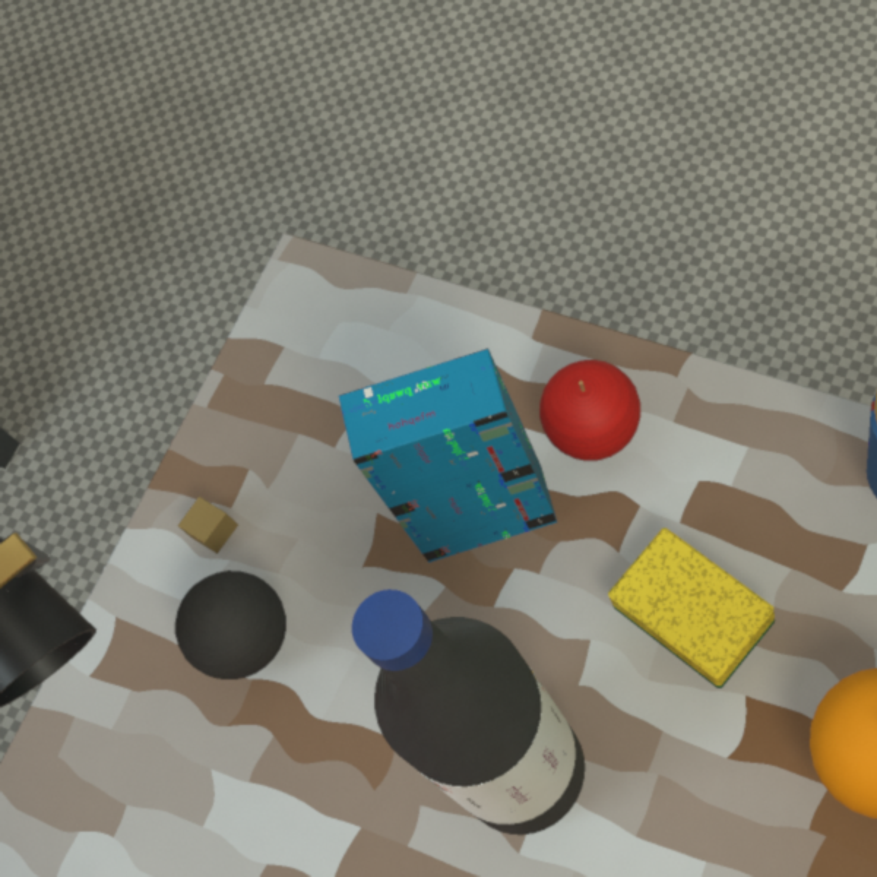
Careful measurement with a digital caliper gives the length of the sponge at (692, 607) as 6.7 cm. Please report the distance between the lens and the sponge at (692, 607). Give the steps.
Actual span ≈ 6.7 cm, as given
Opposite edges: (635, 562), (751, 651)
Span in pixels = sqrt((751 - 635)^2 + (651 - 562)^2) = 146 px
Focal length ≈ 1480 px
Distance = focal length * actual span / span in pixels = 1480 * 6.7 / 146 = 67.9 cm
